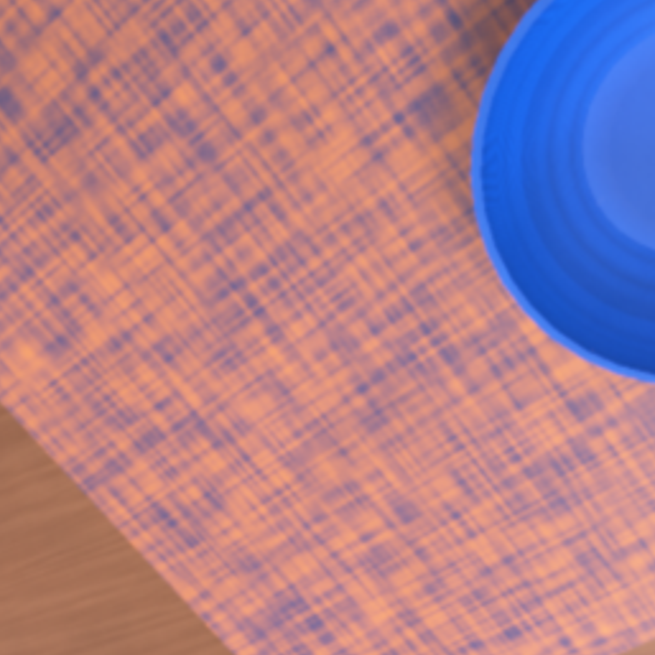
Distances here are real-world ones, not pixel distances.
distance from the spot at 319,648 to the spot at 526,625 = 9.3 centimeters
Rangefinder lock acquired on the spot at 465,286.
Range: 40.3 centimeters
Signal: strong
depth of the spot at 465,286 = 40.3 centimeters
